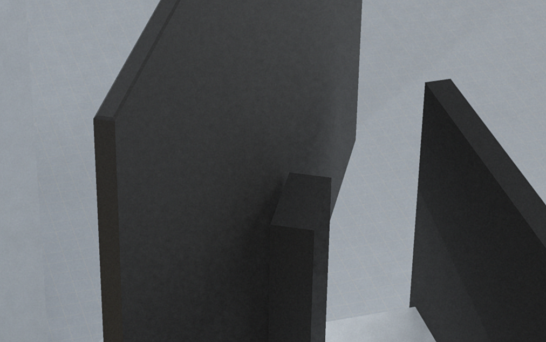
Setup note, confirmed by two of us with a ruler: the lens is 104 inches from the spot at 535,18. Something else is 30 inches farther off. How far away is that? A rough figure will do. 134 inches
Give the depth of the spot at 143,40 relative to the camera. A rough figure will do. 21 inches
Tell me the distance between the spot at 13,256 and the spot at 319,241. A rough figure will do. 42 inches
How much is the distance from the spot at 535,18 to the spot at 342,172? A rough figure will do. 65 inches
